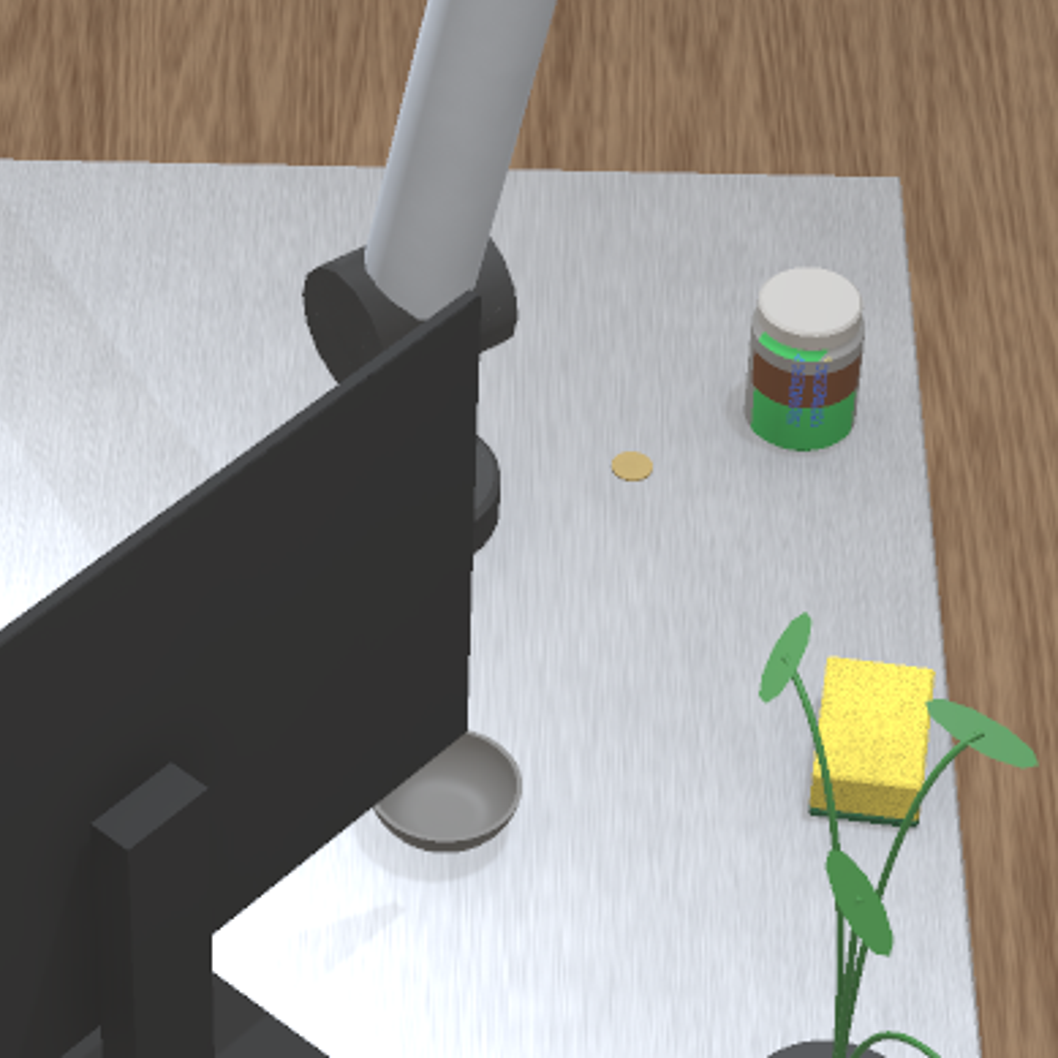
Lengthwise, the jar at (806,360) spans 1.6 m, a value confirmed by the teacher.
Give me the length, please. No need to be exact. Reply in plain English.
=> Roughly 0.1 m. The 1.6 m figure must have the wrong number or unit.
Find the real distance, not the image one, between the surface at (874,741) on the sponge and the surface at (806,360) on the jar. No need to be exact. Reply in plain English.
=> About 0.3 m.
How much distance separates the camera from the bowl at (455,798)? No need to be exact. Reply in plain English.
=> I'd say 2.6 m.
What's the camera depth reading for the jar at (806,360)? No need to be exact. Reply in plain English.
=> Depth: 2.7 m.
